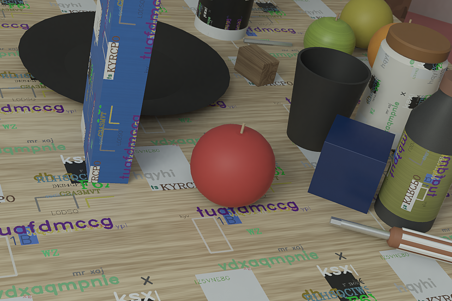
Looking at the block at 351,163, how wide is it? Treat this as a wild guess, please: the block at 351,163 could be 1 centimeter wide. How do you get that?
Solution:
Distance from the camera ≈ 74.3 cm
Edge pixels: (321, 152), (382, 174)
Size in the image = sqrt((382 - 321)^2 + (174 - 152)^2) = 65 px
Focal length ≈ 790 px
True size = distance from the camera * size in the image / focal length = 74.3 * 65 / 790 = 6.1 cm
